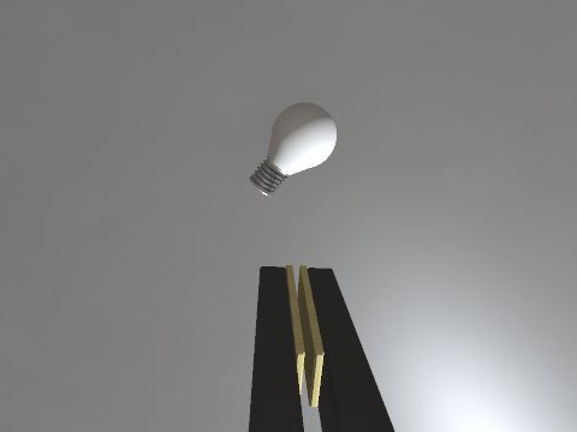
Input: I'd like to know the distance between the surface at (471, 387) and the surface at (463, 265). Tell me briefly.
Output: Estimated: 11.1 cm.
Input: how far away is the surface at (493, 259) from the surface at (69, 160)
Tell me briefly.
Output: Close to 28 cm.
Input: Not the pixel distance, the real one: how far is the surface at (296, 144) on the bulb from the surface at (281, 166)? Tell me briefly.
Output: The distance is about 1.6 cm.
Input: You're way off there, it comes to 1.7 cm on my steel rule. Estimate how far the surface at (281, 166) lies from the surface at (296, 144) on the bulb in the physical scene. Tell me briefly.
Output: Straight line: 1.7 cm.
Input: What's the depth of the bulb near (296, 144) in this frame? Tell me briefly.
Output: 20.8 cm from the camera.
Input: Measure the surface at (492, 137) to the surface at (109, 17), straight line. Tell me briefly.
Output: Straight line: 23.3 cm.
